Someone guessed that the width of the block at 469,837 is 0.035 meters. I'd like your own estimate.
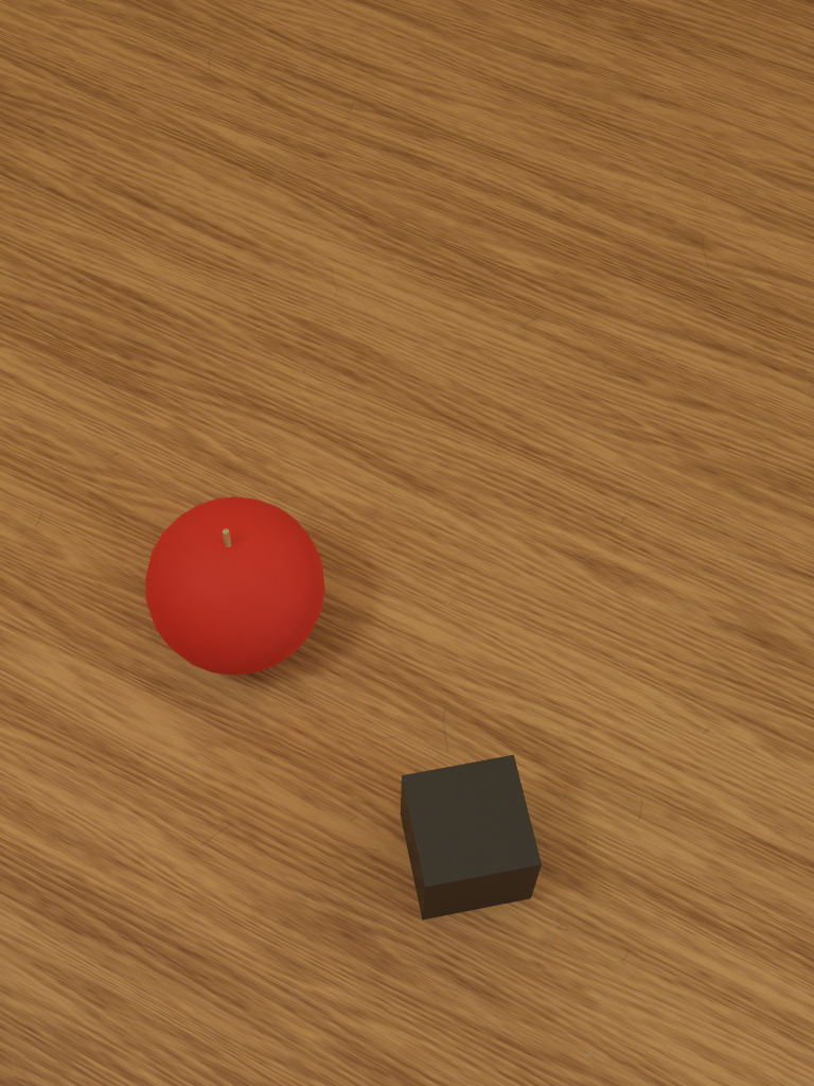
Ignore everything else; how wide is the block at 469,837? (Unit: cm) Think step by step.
Distance ≈ 54.1 cm
Edge pixels: (407, 848), (530, 824)
Size in pixels = √((530 - 407)² + (848 - 824)²) = 125 px
Focal length ≈ 1450 px
Real size = distance × size in pixels / focal length = 54.1 × 125 / 1450 = 4.7 cm
